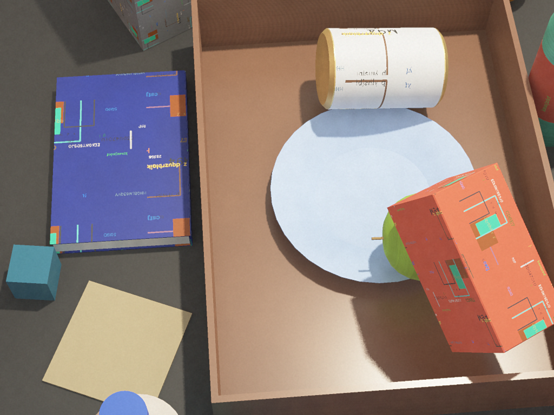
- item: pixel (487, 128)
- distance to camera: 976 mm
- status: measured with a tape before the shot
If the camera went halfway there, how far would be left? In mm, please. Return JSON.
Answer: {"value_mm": 488}
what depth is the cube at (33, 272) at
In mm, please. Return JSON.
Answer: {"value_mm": 865}
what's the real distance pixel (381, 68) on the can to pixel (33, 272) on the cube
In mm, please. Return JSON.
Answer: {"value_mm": 353}
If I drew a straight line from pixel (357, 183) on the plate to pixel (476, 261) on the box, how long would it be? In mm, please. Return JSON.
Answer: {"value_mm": 222}
